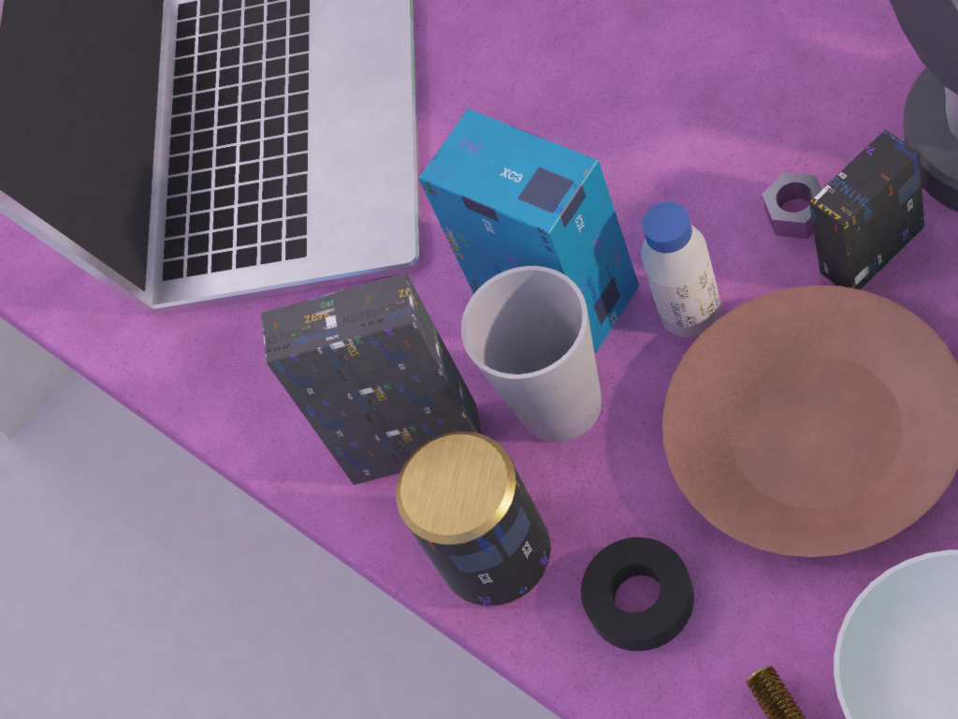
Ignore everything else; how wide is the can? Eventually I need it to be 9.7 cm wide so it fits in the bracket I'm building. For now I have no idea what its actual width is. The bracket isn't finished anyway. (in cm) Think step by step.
Depth ~ 108.7 cm
Opposite edges: (425, 552), (524, 486)
Size in pixels = sqrt((524 - 425)**2 + (552 - 486)**2) = 119 px
Focal length ~ 1820 px
Physical size = depth * size in pixels / focal length = 108.7 * 119 / 1820 = 7.1 cm
